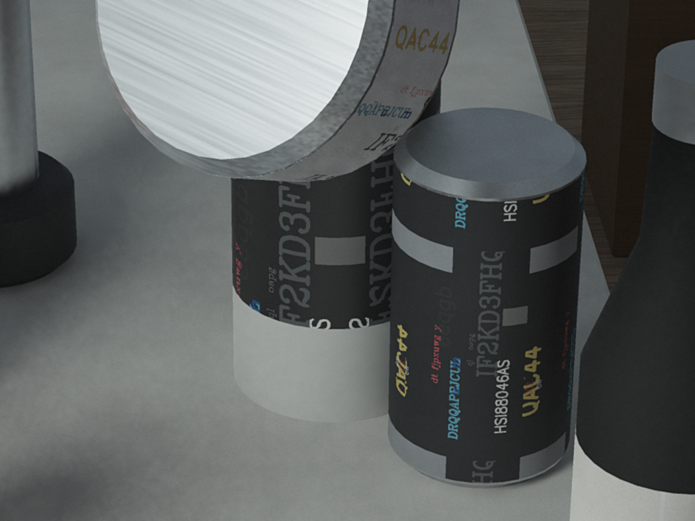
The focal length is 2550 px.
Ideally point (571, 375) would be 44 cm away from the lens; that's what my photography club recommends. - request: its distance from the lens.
Roughly 90.5 cm
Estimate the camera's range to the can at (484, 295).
Roughly 86.3 cm
